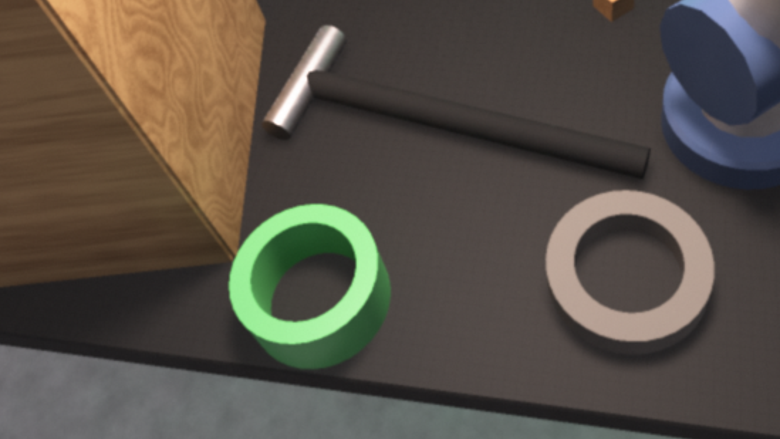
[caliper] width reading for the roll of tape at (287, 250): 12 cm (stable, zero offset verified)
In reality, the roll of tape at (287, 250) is 12 cm wide.
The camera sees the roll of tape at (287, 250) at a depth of 74 cm.
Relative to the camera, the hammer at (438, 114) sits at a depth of 81 cm.
